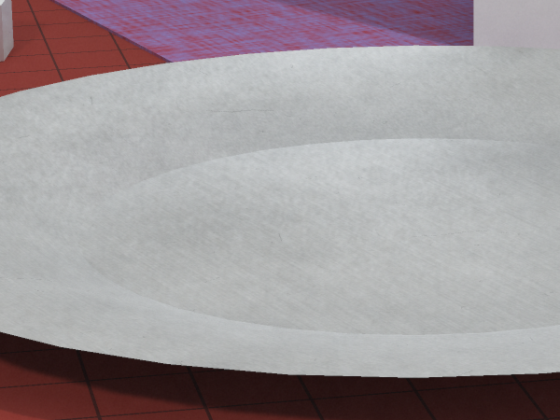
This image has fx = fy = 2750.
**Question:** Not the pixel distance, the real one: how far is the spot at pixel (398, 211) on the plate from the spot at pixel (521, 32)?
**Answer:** I get 0.178 m.

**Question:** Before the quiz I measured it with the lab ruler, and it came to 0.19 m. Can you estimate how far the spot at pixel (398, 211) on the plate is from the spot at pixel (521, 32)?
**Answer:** No need to estimate: it's 0.19 m.

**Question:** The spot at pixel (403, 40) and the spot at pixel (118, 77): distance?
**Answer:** Straight line: 0.138 m.

